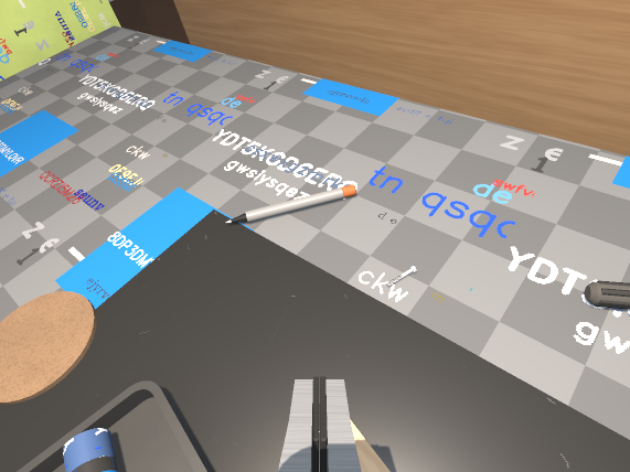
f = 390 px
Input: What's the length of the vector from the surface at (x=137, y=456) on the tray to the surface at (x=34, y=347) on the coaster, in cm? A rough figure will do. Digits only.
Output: 14
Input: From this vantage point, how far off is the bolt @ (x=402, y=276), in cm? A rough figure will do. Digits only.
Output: 30
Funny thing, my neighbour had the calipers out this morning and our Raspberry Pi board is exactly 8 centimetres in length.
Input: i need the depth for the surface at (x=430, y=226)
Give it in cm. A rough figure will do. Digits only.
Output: 33
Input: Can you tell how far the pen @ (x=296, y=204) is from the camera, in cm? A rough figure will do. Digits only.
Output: 36
